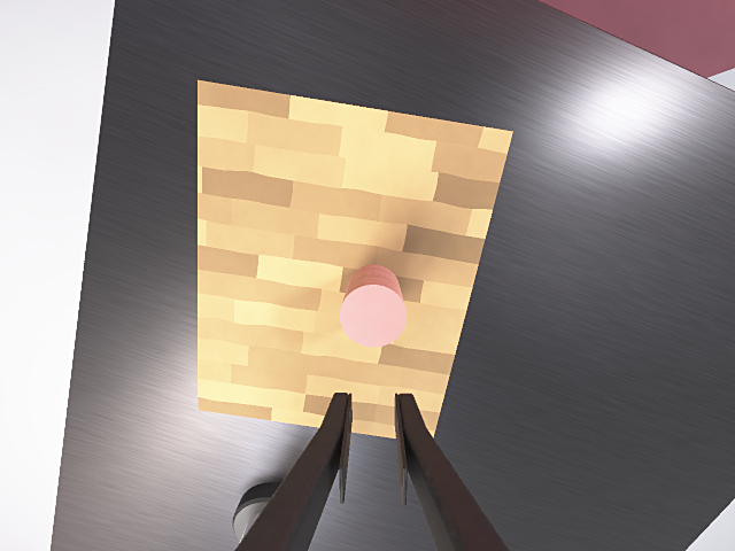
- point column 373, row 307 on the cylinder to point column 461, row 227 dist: 4.4 in
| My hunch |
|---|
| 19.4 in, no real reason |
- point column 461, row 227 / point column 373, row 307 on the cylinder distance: 4.4 in
